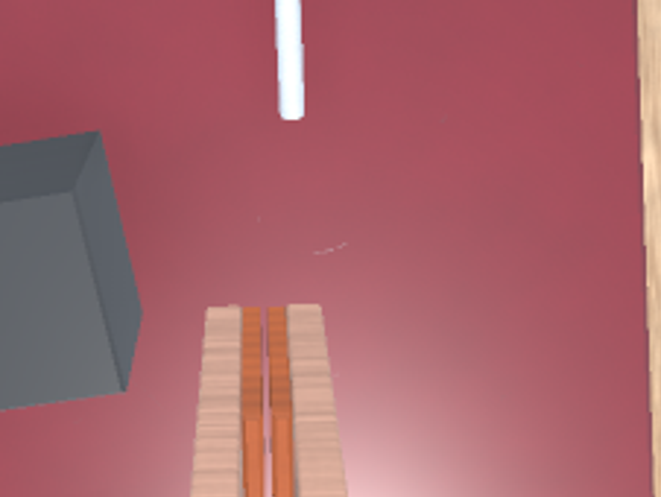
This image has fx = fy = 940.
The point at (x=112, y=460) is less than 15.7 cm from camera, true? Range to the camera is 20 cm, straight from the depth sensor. no
